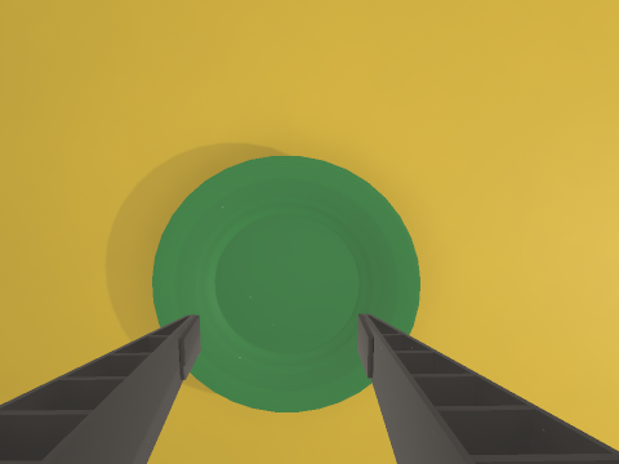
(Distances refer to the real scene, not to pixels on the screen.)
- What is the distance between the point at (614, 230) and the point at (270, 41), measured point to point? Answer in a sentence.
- My estimate is 243 mm.
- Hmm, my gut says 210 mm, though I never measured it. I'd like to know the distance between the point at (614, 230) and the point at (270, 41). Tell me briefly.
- About 243 mm apart.
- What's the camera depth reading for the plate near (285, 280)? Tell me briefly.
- Roughly 245 mm.
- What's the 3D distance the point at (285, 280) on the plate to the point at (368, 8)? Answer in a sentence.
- The distance is about 168 mm.
